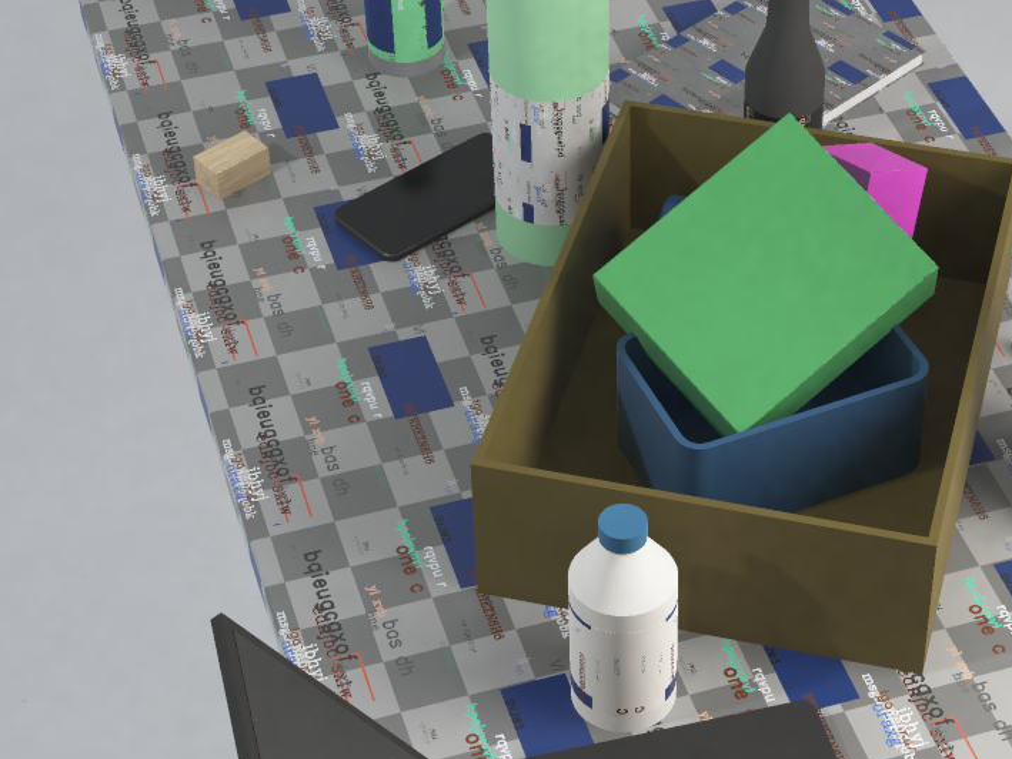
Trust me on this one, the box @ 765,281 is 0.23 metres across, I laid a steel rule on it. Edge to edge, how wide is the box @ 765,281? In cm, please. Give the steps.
True size = 23.0 cm (your figure)
No estimate is needed, so the answer is 23.0 cm.
